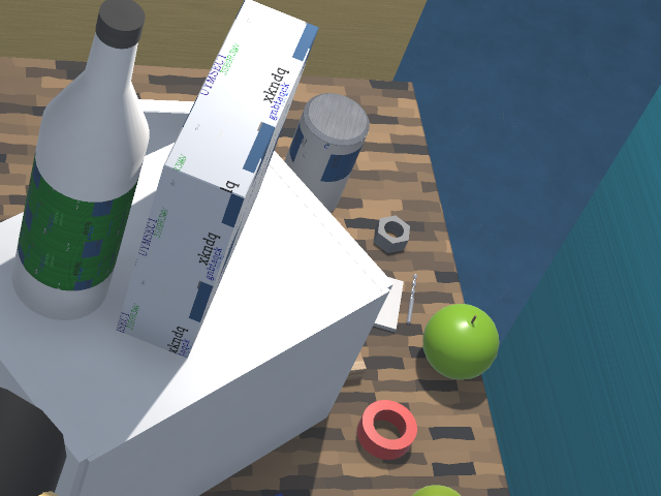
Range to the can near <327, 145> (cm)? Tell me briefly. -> 160.5 centimetres.
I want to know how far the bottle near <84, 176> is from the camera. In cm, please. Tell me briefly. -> Maybe 116 centimetres.
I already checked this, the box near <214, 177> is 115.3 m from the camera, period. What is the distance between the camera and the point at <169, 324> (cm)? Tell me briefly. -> 128 centimetres.
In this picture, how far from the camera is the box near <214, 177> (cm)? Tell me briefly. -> 115.3 m can't be right. It looks like about 115.3 centimetres.
